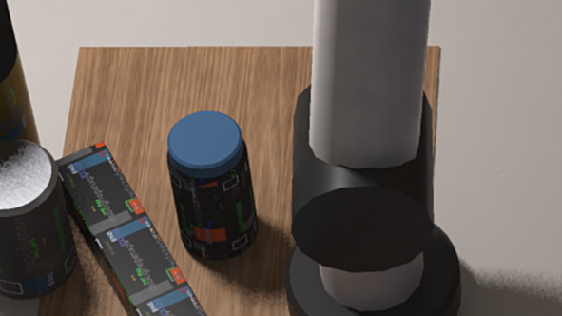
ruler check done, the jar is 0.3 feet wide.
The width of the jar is 0.3 feet.
